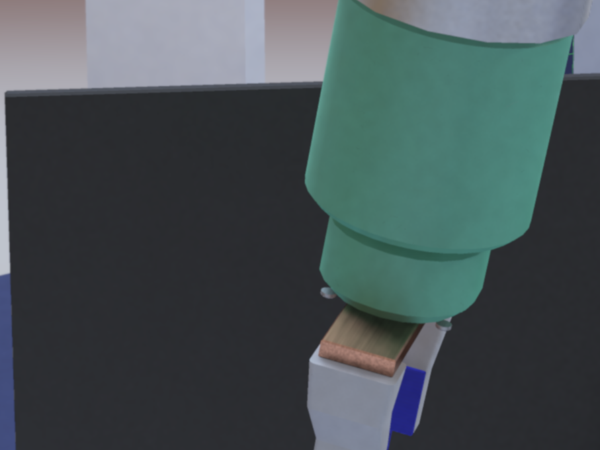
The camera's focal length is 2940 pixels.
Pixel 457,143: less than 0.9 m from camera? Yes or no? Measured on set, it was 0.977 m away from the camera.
No.

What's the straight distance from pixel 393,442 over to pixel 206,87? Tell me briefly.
Straight line: 0.175 m.

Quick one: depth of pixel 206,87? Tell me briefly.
1.212 m.

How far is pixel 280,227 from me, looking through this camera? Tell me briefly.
It's 1.228 m away.

